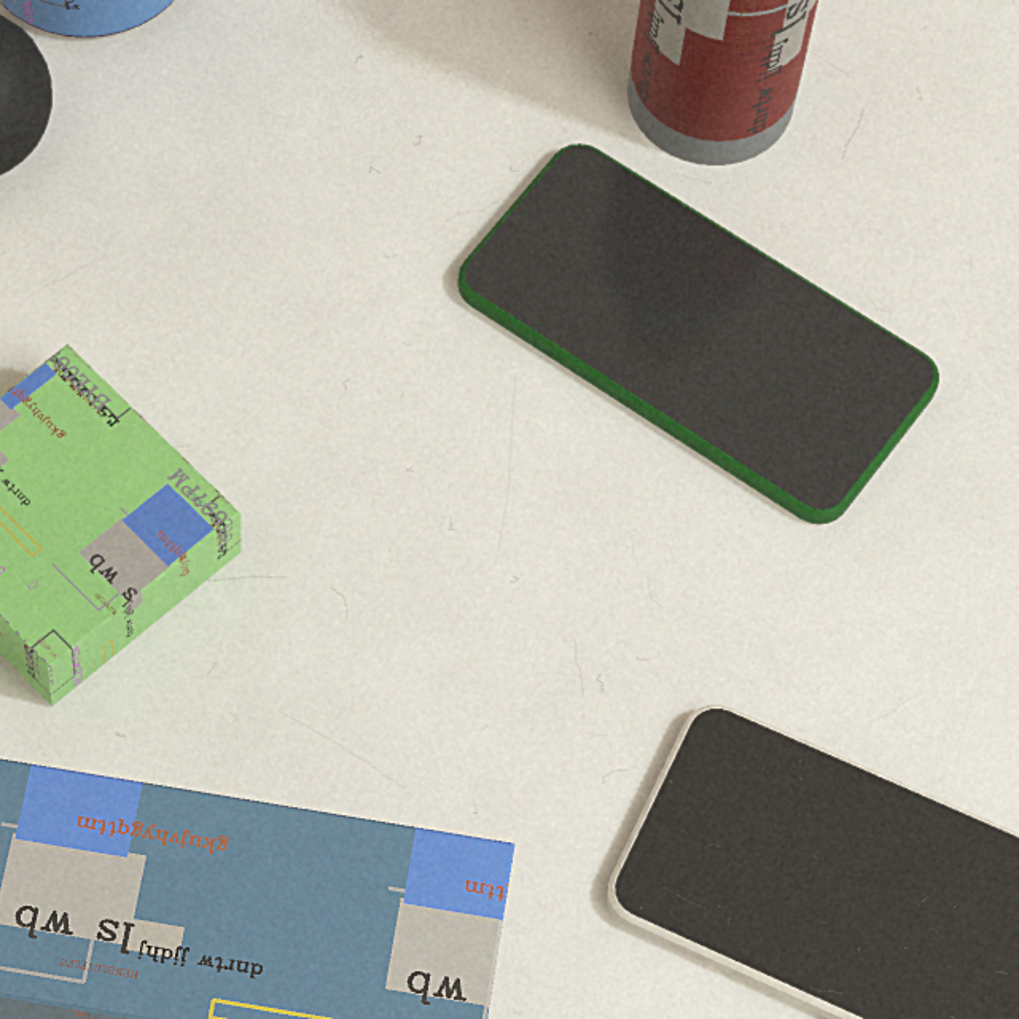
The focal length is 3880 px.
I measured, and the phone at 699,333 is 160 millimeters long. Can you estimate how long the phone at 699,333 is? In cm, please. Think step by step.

Actual size ~ 16.0 cm (your figure)
Answer: 16.0 cm
